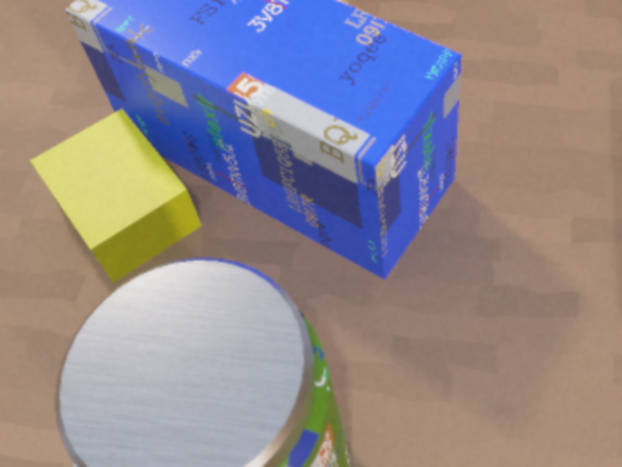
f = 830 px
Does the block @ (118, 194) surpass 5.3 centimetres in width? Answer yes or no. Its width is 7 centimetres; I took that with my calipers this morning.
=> yes
